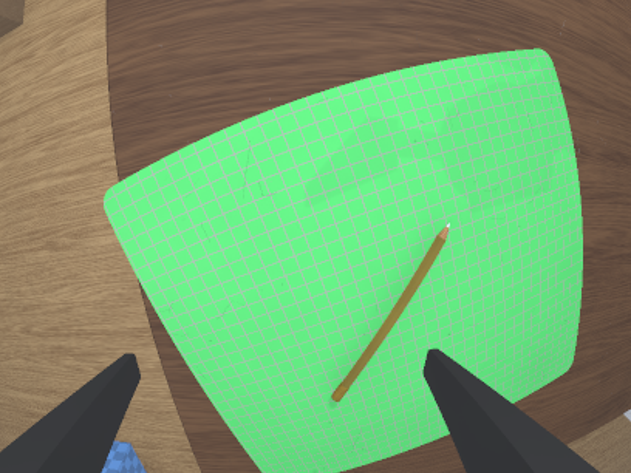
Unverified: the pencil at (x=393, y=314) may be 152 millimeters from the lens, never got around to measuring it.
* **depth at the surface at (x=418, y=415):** 237 millimeters
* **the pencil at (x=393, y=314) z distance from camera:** 203 millimeters
